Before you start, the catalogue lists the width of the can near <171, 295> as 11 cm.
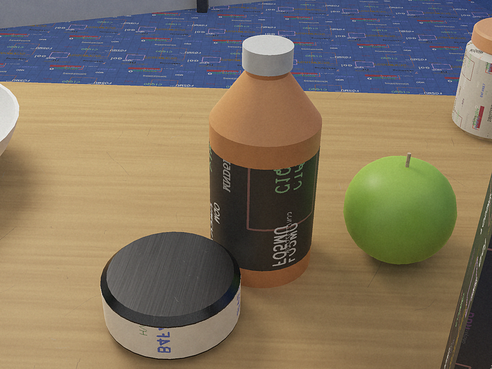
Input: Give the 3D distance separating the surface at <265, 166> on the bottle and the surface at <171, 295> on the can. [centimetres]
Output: 12.6cm
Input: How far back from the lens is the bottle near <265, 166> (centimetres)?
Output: 53.9cm
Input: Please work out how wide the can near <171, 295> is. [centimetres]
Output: 11cm
